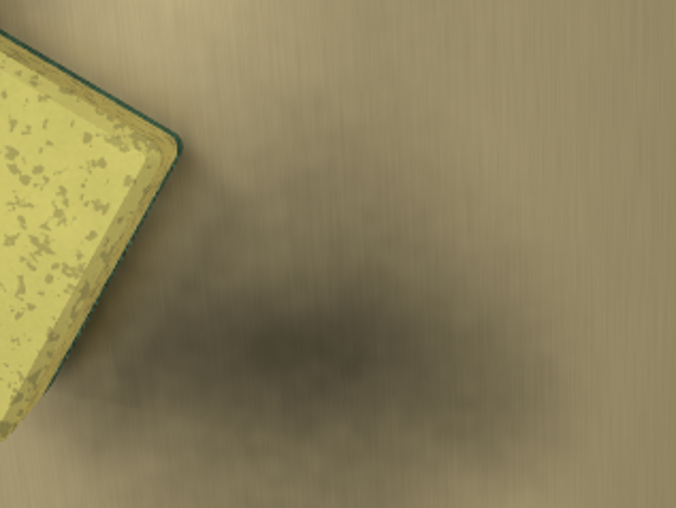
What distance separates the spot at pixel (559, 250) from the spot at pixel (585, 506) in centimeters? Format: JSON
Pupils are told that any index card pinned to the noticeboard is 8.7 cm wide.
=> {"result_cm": 5}
